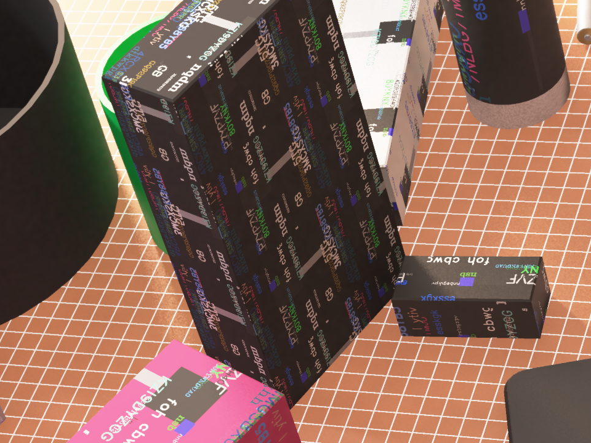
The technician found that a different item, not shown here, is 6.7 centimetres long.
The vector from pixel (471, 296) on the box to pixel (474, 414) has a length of 5 centimetres.
